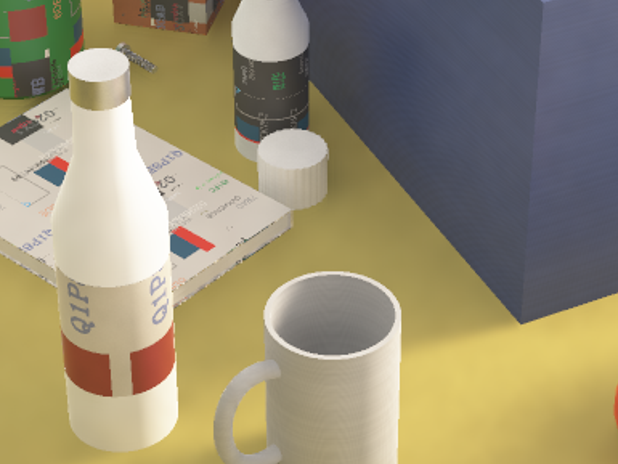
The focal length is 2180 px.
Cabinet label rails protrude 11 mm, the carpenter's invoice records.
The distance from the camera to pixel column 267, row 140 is 1362 mm.
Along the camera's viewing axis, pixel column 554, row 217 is 1229 mm out.
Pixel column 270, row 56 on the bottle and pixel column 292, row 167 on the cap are 70 mm apart.
